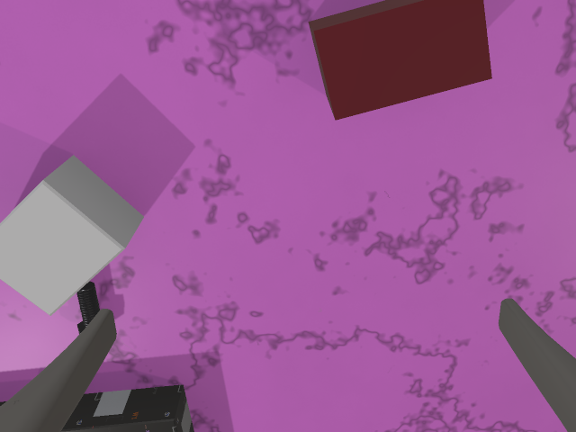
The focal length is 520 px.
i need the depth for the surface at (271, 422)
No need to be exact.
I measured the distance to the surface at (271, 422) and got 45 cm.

45 cm

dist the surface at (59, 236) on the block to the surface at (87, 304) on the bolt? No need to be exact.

8 cm

